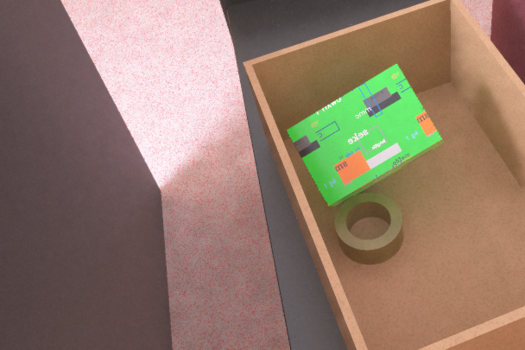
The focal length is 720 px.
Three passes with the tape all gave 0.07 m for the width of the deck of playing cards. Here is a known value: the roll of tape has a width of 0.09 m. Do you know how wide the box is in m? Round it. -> 0.12
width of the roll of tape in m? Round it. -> 0.09
